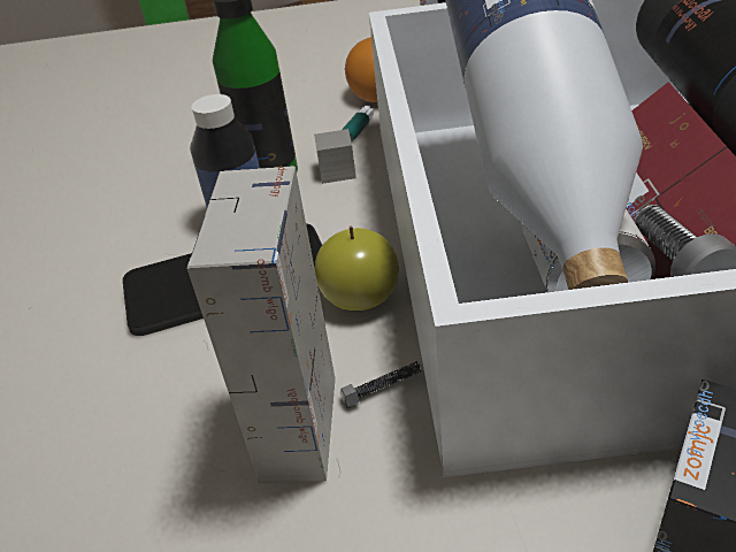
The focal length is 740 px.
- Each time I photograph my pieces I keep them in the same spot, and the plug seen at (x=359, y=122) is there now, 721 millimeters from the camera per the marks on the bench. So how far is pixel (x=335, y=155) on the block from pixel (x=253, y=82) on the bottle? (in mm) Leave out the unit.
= 95
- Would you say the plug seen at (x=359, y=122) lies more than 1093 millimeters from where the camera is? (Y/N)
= N
